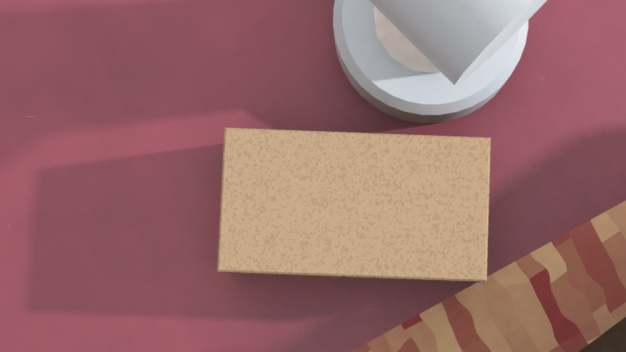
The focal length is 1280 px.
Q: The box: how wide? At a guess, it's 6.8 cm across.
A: around 5.9 cm
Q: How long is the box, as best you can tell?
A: around 10.9 cm
